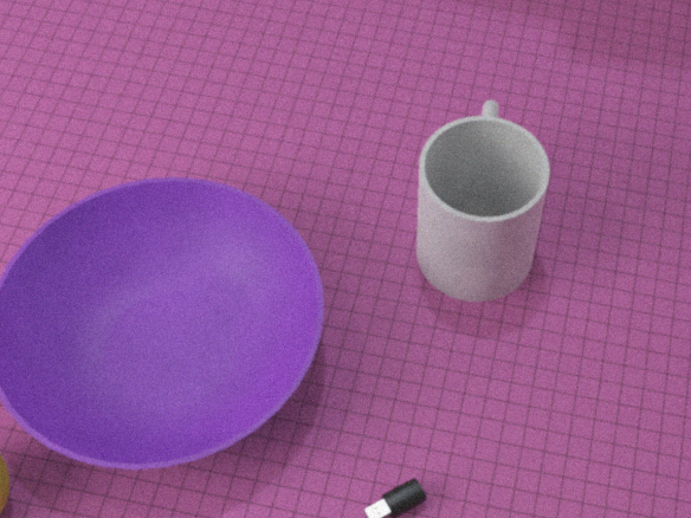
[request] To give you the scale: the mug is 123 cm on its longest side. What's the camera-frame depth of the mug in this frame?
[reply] about 711 mm
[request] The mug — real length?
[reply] 123 cm can't be right. It looks like about 123 mm.
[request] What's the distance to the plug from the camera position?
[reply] about 610 mm
